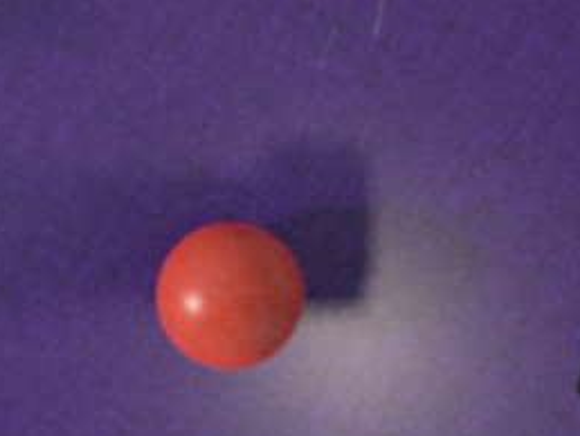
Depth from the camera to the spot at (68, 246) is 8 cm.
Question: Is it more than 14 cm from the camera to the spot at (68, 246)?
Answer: nope

